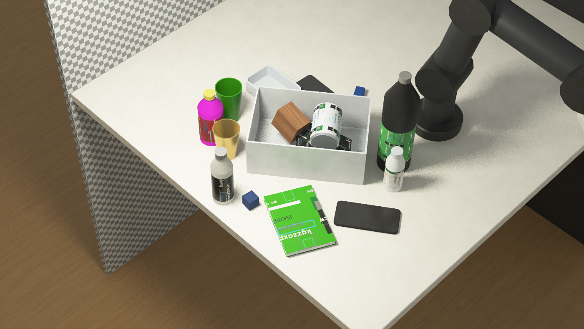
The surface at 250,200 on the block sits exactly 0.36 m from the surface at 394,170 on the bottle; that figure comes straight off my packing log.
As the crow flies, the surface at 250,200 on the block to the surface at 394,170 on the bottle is 0.36 m.
